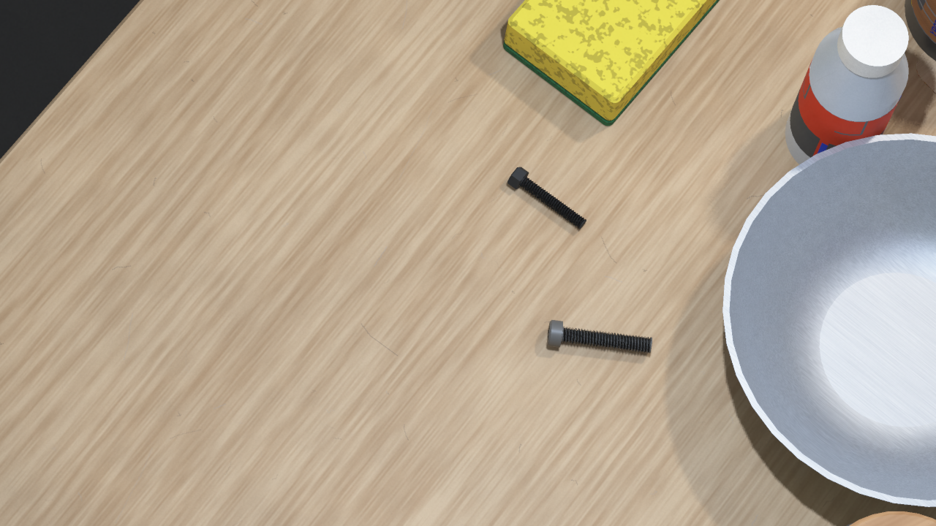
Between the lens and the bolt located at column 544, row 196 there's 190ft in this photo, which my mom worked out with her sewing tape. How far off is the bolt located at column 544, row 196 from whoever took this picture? It looks closer to 5.3ft, so I'd double-check that 190ft.
